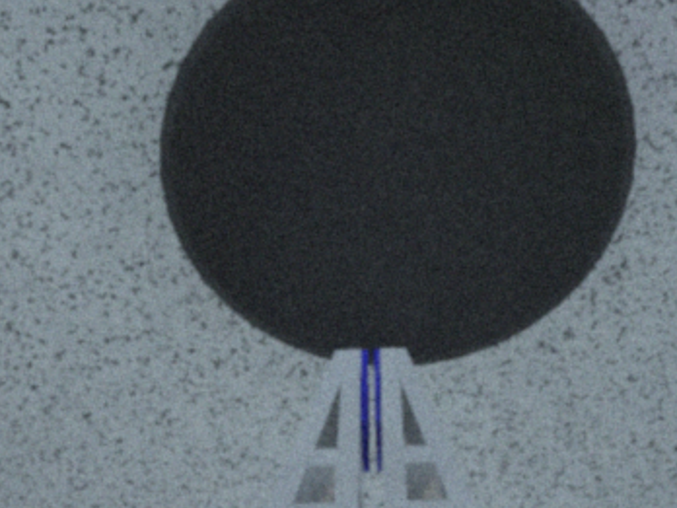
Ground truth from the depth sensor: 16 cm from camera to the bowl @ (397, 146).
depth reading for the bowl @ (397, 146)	16 cm.
